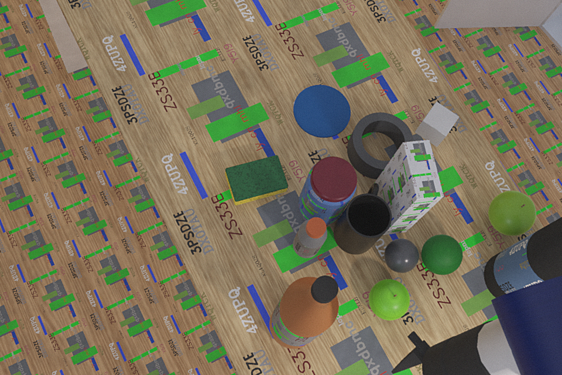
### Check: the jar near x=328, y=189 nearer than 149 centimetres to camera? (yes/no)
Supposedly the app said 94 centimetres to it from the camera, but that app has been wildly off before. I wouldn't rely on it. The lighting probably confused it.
yes

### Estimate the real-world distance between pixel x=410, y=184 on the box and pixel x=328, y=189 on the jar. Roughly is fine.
approximately 12 centimetres

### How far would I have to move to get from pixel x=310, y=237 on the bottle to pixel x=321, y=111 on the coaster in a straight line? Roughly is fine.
approximately 28 centimetres

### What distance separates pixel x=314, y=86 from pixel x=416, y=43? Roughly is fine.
approximately 23 centimetres

